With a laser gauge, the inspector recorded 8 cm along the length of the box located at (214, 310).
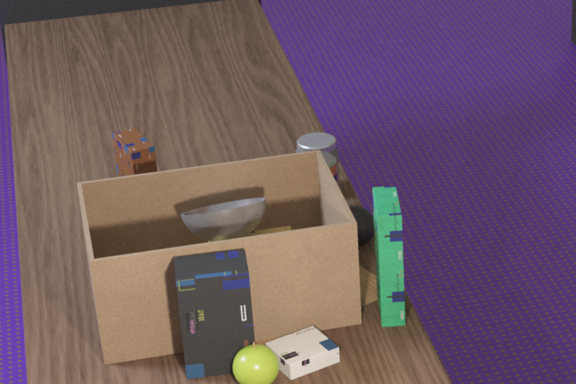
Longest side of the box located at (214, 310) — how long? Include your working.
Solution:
True size ≈ 8.0 cm, as given
There's nothing to calculate: the length is 8.0 cm.
